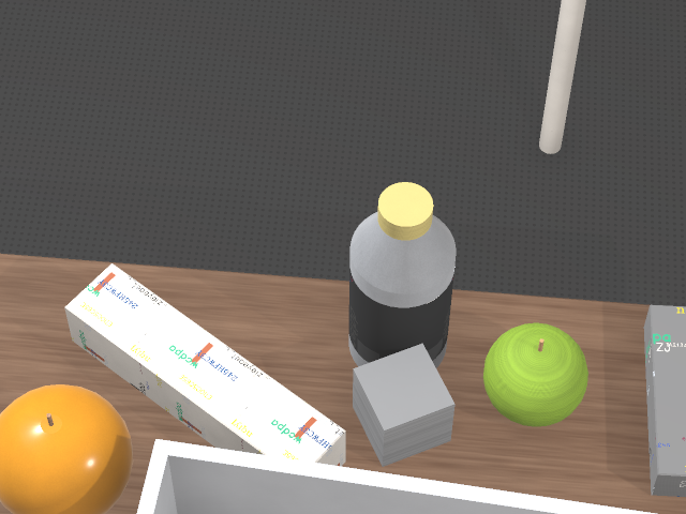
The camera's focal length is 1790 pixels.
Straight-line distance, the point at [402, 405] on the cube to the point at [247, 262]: 1167 millimeters.
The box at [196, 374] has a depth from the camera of 1032 millimeters.
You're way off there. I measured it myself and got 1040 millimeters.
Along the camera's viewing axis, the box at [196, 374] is 1040 millimeters out.
